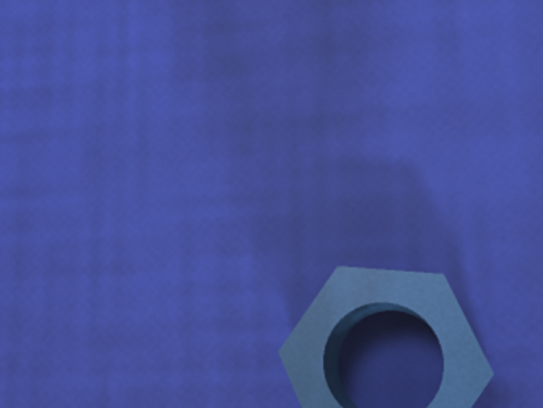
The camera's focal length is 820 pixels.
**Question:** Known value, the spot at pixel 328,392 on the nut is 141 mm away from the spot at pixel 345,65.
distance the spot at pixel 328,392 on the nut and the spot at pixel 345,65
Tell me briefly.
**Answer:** That's given as 141 mm.

